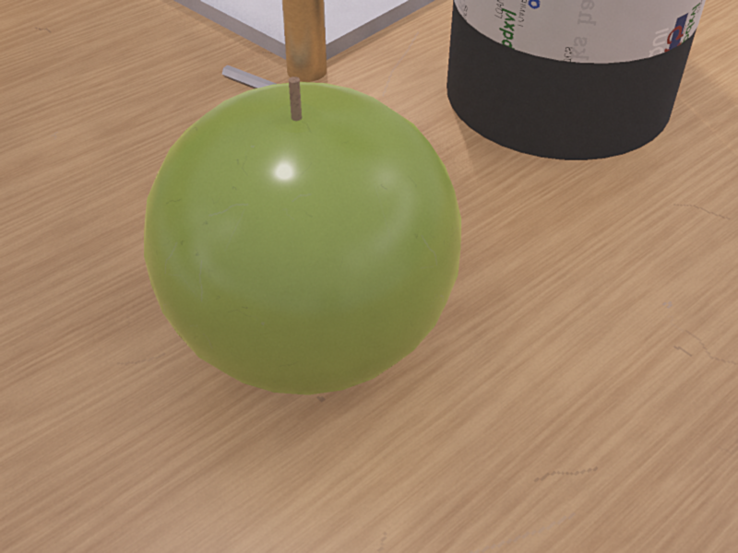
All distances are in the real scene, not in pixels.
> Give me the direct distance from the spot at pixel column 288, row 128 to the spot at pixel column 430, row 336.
Around 8.4 centimeters
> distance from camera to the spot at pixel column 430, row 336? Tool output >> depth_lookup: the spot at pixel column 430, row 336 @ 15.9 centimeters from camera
15.9 centimeters
